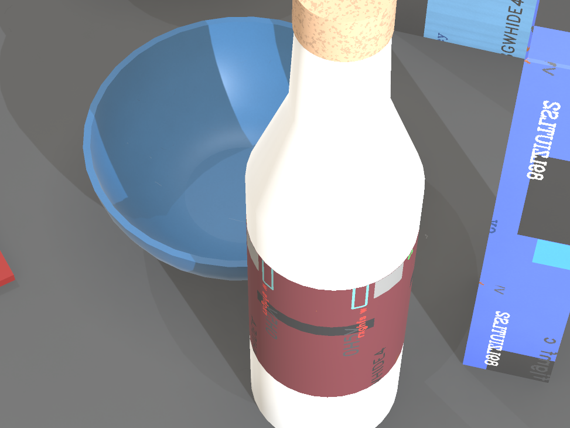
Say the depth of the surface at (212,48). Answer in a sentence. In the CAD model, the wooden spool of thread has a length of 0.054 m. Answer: The depth of the surface at (212,48) is 0.677 m.
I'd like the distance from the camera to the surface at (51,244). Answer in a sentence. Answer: In camera coordinates, the surface at (51,244) has a depth of 0.657 m.
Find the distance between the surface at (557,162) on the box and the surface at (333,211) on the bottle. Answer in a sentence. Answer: A string stretched from the surface at (557,162) on the box to the surface at (333,211) on the bottle would measure 0.08 m.
